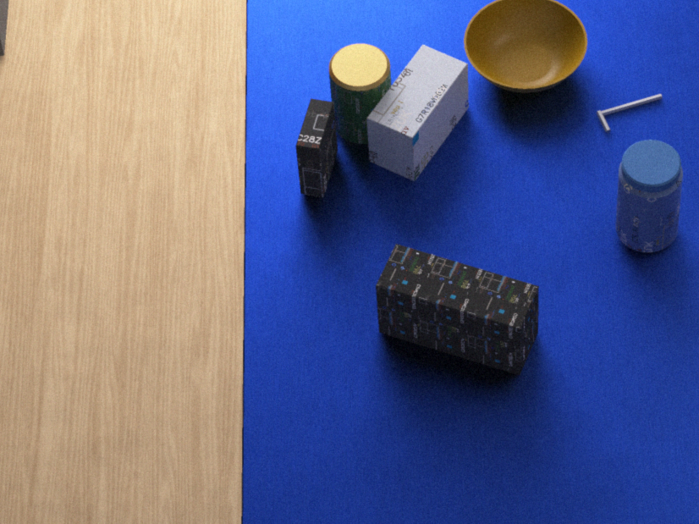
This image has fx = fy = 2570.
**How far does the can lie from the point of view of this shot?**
3.06 m

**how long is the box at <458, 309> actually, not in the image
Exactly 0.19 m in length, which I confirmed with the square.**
0.19 m

